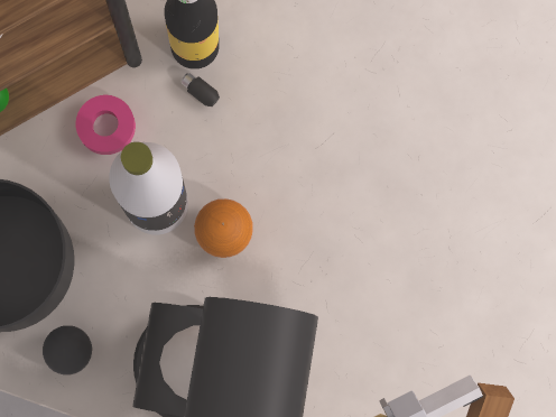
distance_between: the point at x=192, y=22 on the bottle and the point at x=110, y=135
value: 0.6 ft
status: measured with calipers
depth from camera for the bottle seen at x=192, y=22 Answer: 4 ft
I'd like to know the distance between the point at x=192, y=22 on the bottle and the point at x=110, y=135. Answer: 0.6 ft
